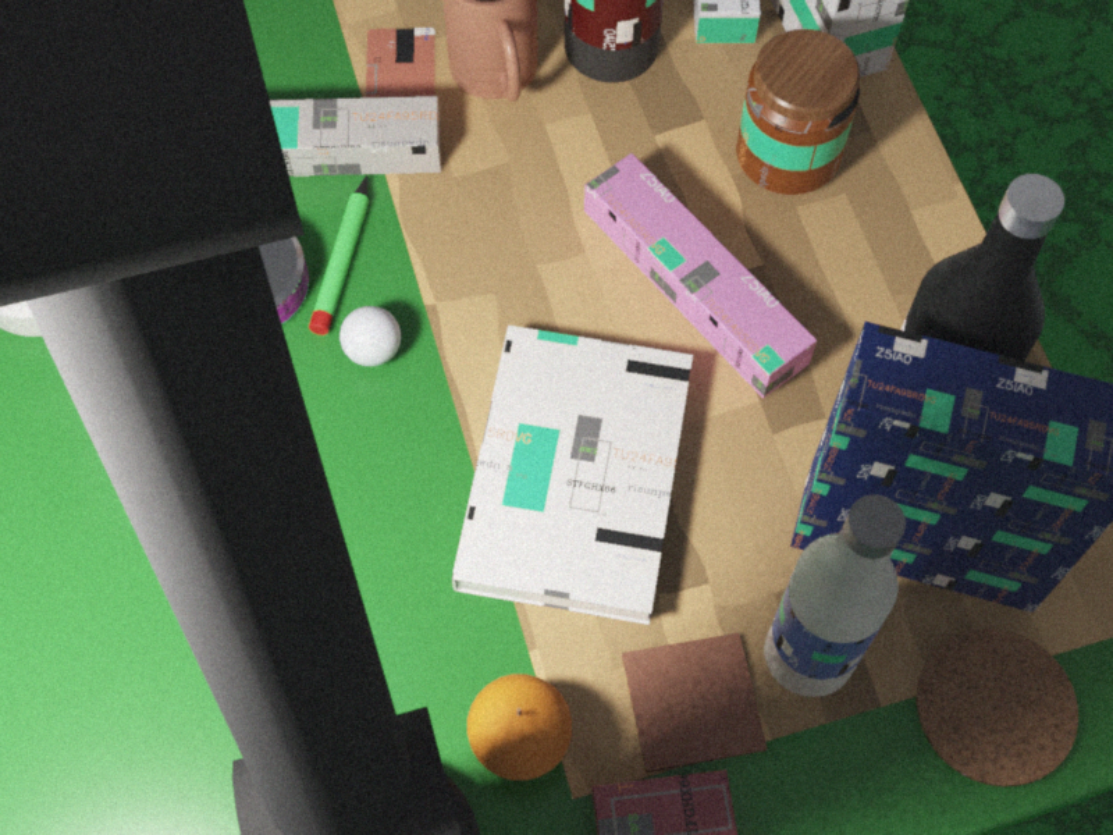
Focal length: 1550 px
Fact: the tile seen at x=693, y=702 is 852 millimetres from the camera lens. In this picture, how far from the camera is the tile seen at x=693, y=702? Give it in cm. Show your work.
Distance from the camera ≈ 85.2 cm (from the question)
So the depth is 85.2 cm.
